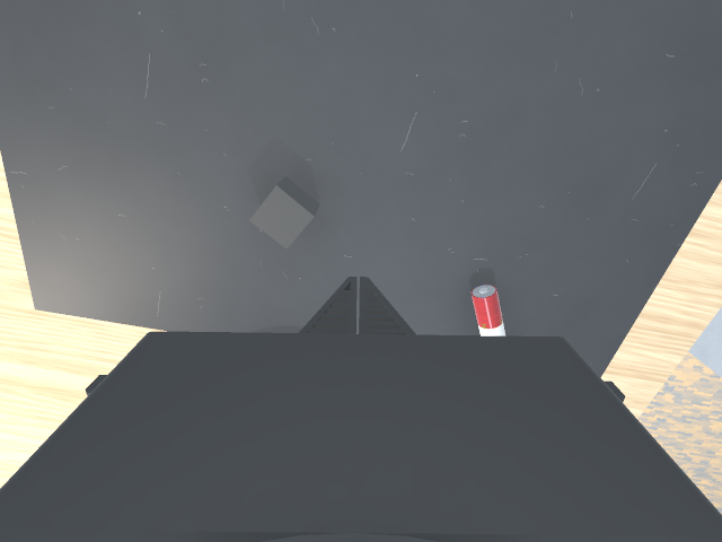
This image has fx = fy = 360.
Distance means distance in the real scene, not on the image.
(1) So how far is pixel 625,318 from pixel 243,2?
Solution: 15.5 inches.
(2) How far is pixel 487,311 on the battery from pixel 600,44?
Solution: 7.9 inches.
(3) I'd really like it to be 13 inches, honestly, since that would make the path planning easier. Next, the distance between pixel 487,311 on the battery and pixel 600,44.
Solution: 7.9 inches.
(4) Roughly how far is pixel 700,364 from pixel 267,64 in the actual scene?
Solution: 69.9 inches.
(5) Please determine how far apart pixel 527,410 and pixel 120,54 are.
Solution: 12.4 inches.
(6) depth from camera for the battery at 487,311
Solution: 12 inches.
